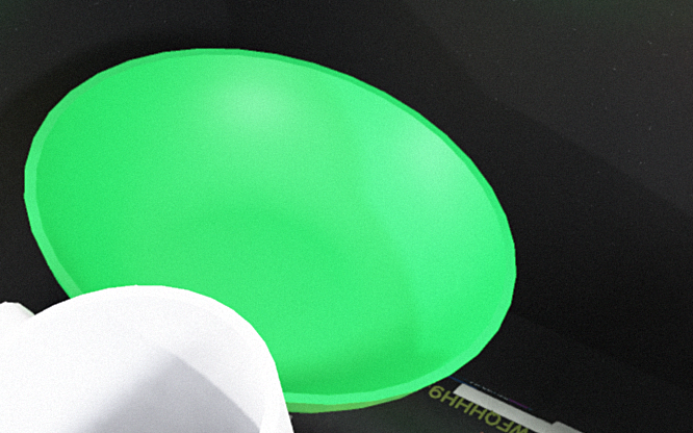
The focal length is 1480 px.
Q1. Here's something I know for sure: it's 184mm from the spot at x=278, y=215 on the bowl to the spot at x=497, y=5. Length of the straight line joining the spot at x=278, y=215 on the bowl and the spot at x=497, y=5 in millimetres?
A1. 184mm

